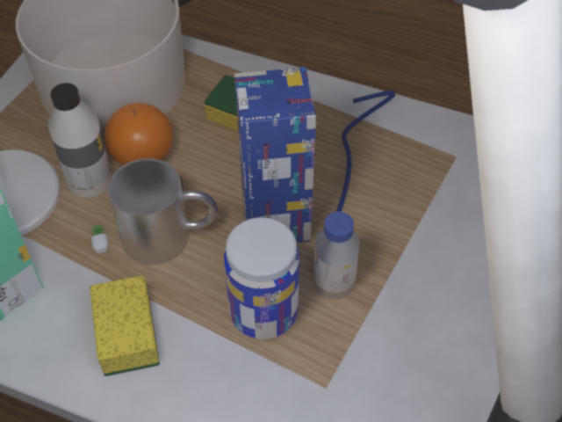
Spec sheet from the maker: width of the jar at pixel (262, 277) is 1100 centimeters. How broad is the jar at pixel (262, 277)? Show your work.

1100 centimeters can't be right, so I'll go by the picture.
Distance from the camera ≈ 82.8 cm
Opposite edges: (226, 278), (298, 278)
Apparent span = 298 − 226 = 72 px
Focal length ≈ 840 px
Real span = distance from the camera × apparent span ÷ focal length = 82.8 × 72 ÷ 840 = 7.1 cm
